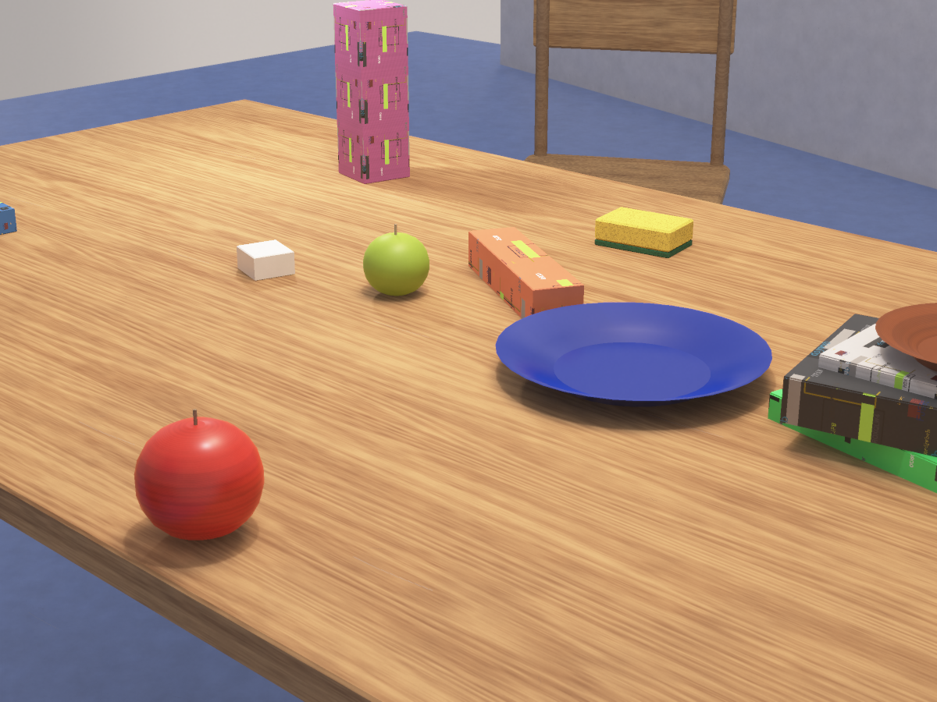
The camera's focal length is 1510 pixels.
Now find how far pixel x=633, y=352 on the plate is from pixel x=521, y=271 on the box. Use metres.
approximately 0.15 metres
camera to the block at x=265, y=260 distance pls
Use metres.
approximately 1.44 metres
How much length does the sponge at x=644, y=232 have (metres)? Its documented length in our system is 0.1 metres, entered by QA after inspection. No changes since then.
0.1 metres
